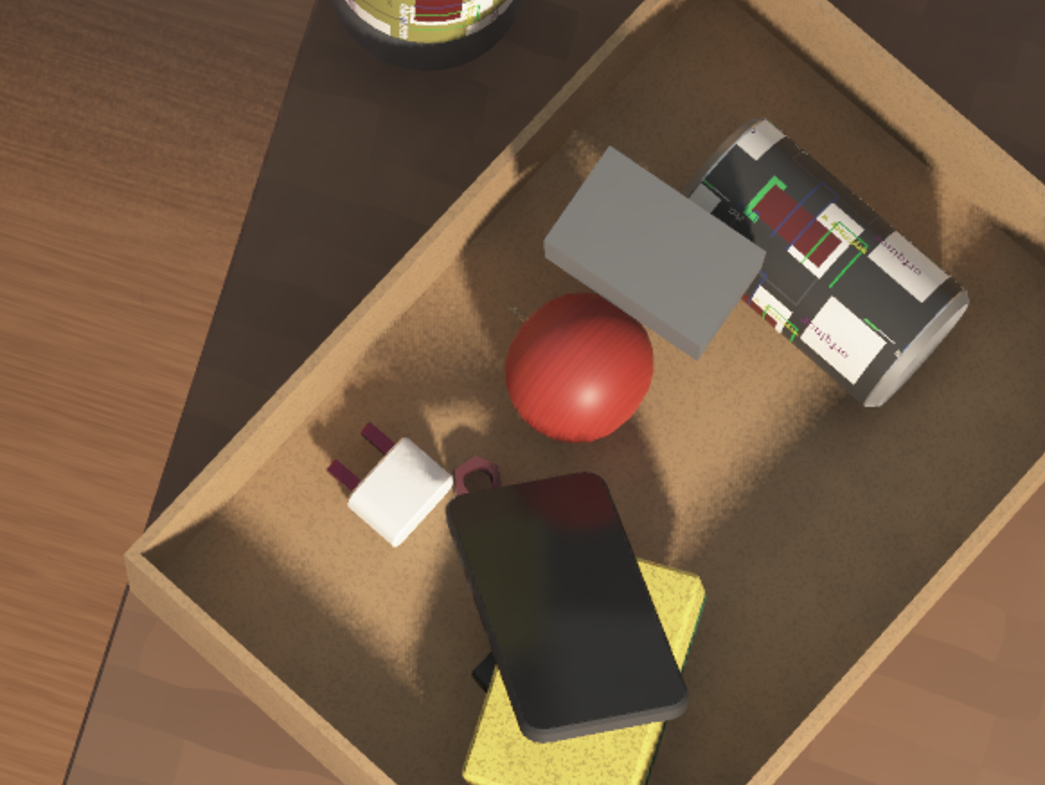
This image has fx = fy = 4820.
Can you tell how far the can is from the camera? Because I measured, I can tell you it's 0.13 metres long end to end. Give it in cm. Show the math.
Actual size = 13.0 cm (your figure)
Endpoints: (703, 166), (926, 357)
Size in pixels = sqrt((926 - 703)**2 + (357 - 166)**2) = 294 px
Depth = focal length * actual size / size in pixels = 4820 * 13.0 / 294 = 213.1 cm
